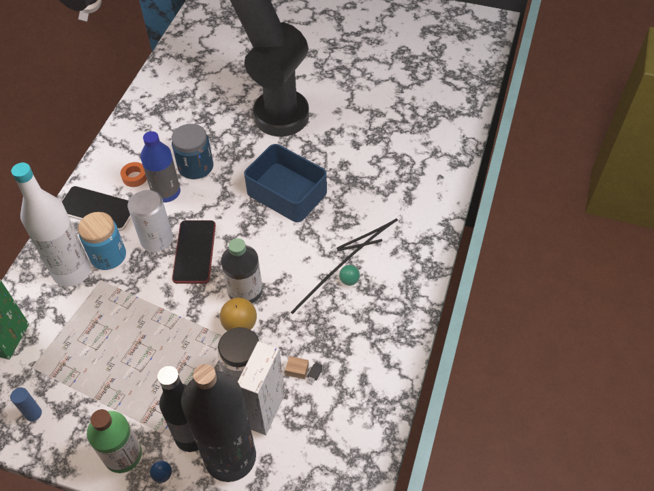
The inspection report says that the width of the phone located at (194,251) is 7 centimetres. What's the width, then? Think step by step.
Physical size = 7.0 cm (given)
There's nothing to calculate: the width is 7.0 cm.
